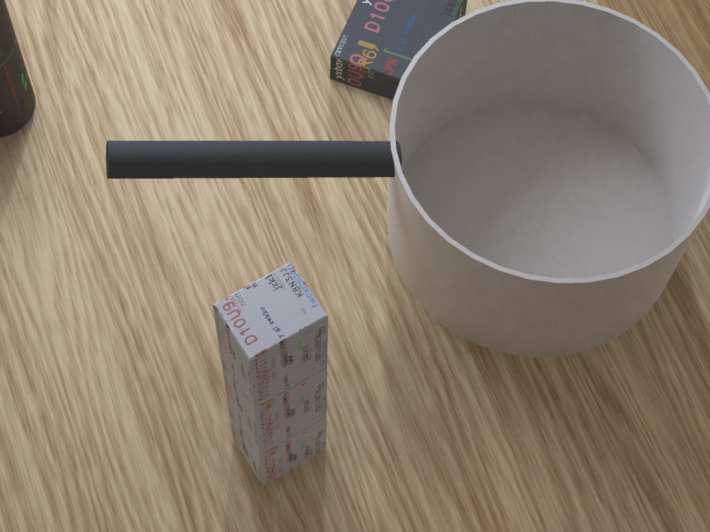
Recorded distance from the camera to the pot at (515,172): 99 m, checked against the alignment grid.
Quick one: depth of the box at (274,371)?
74.7 cm

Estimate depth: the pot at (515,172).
Roughly 99.1 cm. The 99 m figure must have the wrong number or unit.

